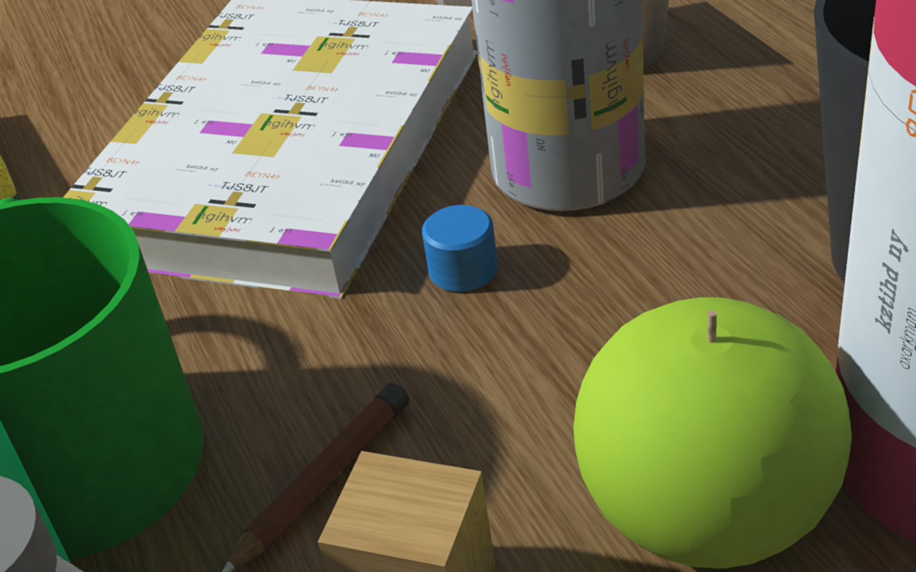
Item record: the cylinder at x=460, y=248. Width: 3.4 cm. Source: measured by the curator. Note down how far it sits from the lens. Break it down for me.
Real span ≈ 3.4 cm (given)
Opposite edges: (425, 254), (494, 242)
Span in pixels = √((494 − 425)² + (254 − 242)²) = 70 px
Focal length ≈ 1300 px
Depth = focal length × real span / span in pixels = 1300 × 3.4 / 70 = 63.1 cm
